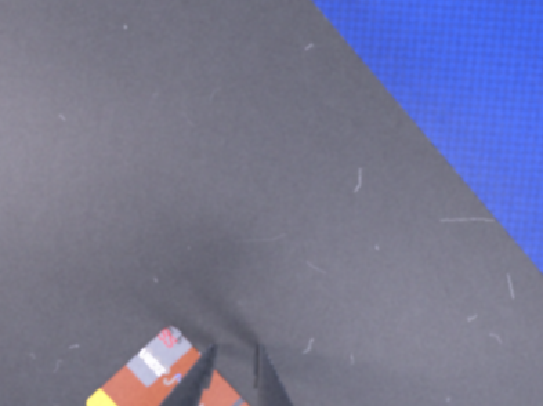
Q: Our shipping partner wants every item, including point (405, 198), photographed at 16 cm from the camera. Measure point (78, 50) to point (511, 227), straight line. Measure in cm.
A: 99.4 cm
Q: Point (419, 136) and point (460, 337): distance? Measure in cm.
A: 8.9 cm
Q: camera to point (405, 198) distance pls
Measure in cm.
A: 12.8 cm
